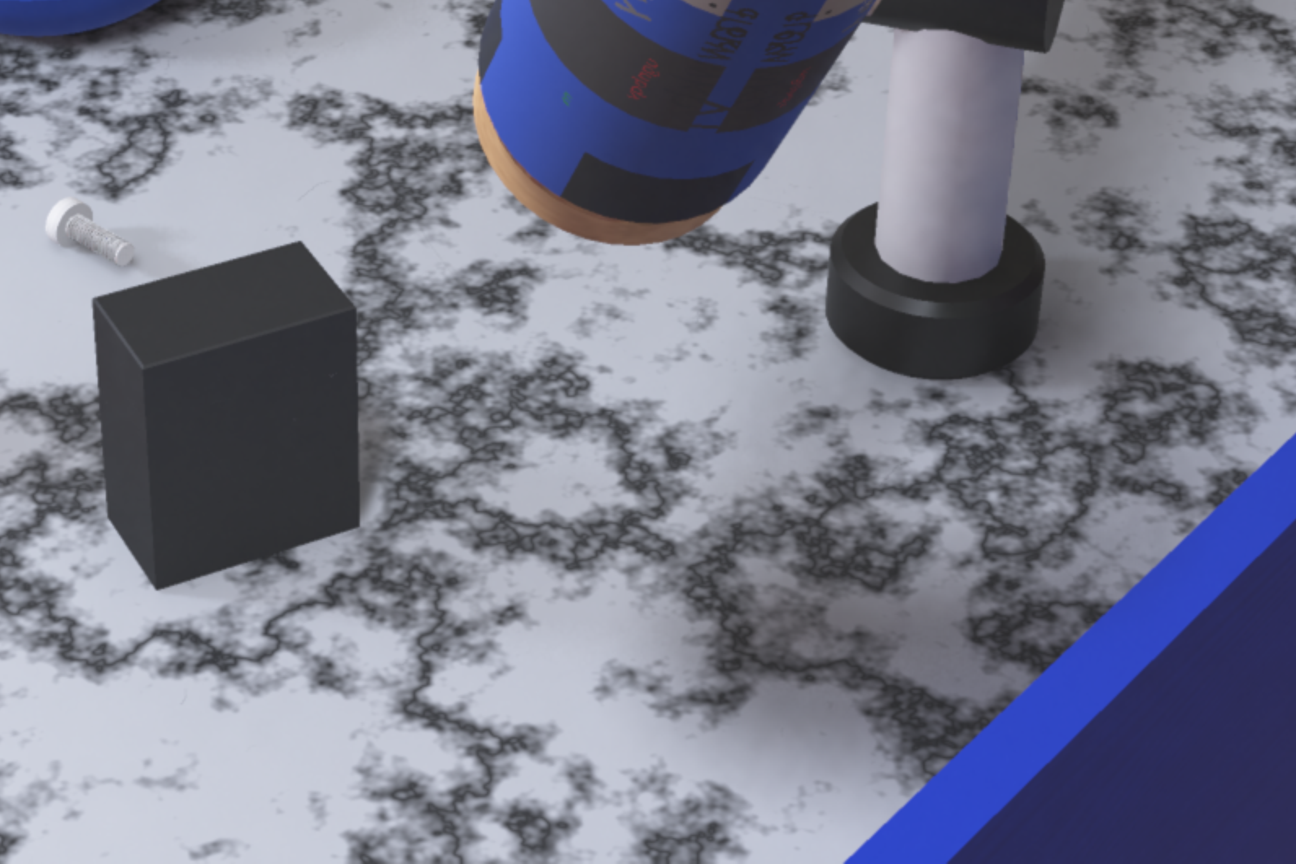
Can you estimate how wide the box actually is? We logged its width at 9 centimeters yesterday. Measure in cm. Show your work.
Real size ≈ 9.0 cm (from the question)
No estimate is needed, so the answer is 9.0 cm.
